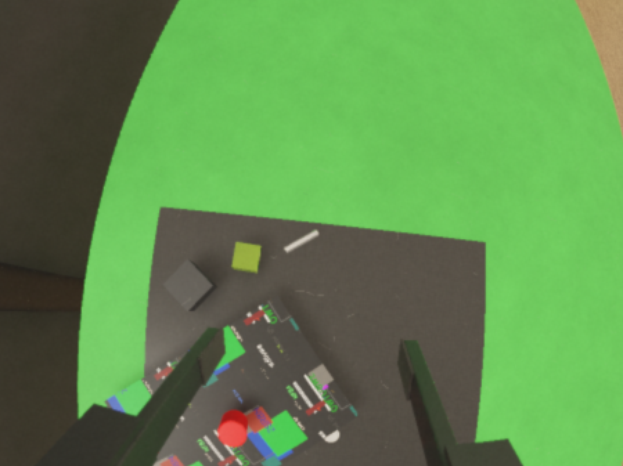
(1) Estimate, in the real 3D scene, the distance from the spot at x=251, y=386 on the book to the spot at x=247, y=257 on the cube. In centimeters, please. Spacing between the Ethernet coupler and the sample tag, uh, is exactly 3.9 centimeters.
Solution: 14.2
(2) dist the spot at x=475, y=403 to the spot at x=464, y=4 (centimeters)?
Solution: 74.7
